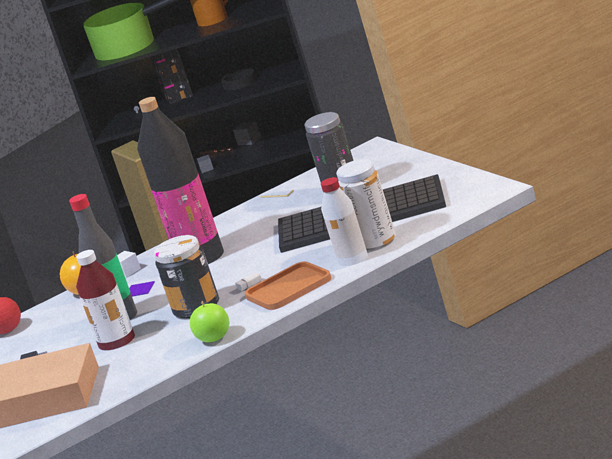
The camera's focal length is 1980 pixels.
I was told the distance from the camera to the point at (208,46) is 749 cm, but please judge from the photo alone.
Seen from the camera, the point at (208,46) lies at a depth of 545 cm.
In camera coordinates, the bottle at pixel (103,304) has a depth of 328 cm.
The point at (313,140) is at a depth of 358 cm.
